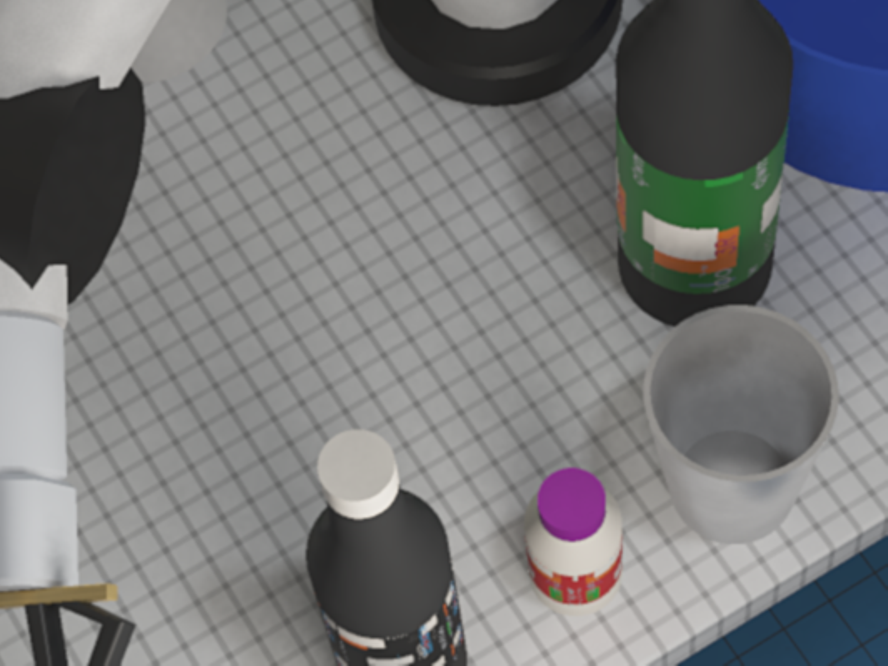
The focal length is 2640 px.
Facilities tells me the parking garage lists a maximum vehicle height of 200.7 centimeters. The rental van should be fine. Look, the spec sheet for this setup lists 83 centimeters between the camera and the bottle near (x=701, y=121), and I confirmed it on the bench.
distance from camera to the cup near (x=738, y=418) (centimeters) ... 92.8
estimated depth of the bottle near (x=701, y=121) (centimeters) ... 83
